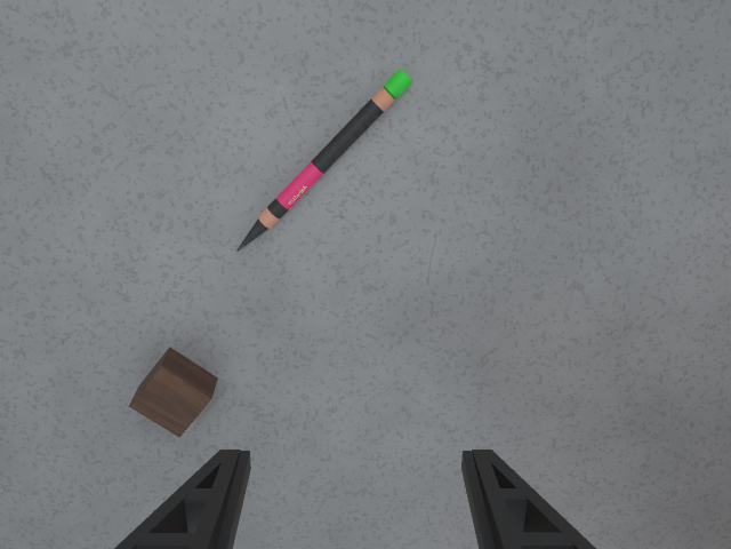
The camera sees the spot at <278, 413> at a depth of 38.6 cm.
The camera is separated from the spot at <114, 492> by 39.9 cm.
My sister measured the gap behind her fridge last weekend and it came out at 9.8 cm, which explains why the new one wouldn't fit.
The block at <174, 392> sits 35.2 cm from the camera.
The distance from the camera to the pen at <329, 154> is 32.9 cm.
